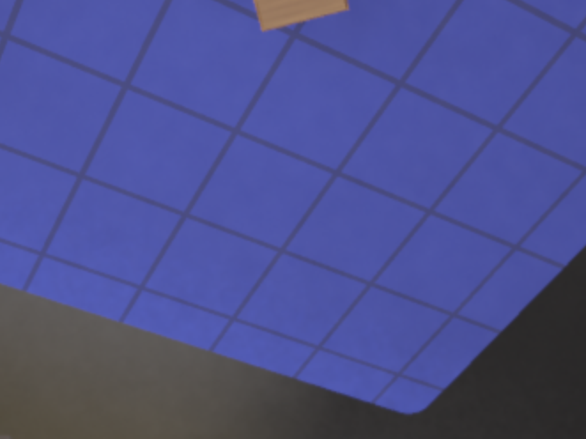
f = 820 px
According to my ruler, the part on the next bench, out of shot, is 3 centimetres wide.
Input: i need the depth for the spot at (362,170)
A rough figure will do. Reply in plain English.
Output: The range from the camera to the spot at (362,170) is 41 centimetres.
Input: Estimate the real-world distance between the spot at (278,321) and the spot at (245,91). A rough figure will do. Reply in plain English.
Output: Going straight from the spot at (278,321) to the spot at (245,91) covers 15 centimetres.
